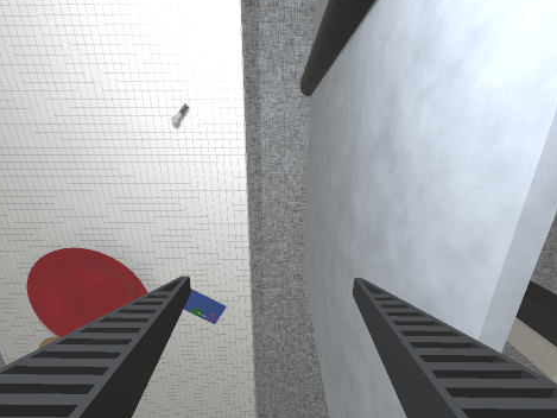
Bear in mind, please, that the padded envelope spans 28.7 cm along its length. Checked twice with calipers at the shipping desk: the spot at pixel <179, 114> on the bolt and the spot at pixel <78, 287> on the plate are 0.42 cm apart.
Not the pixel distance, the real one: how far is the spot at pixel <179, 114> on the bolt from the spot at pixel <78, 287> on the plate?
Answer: That 0.42 cm doesn't fit this picture. I'd estimate 40.1 cm.
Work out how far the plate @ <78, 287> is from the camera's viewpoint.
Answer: about 43.3 cm
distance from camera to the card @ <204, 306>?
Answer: about 44.8 cm
